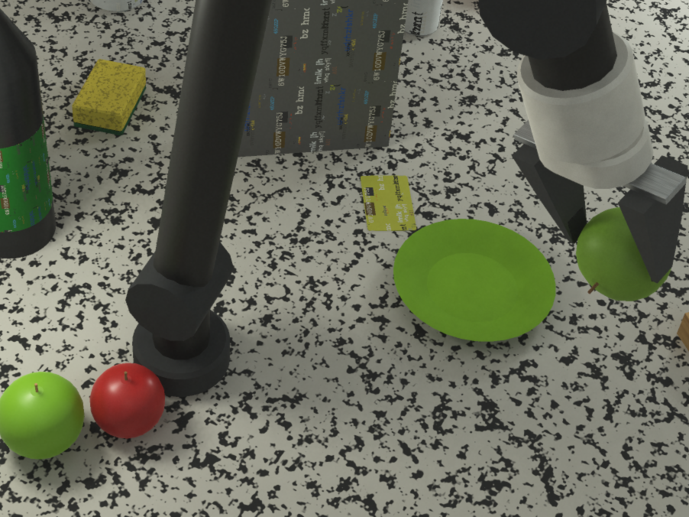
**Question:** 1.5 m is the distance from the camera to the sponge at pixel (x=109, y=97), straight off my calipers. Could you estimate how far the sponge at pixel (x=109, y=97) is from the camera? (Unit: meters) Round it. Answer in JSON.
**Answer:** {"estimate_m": 1.5}

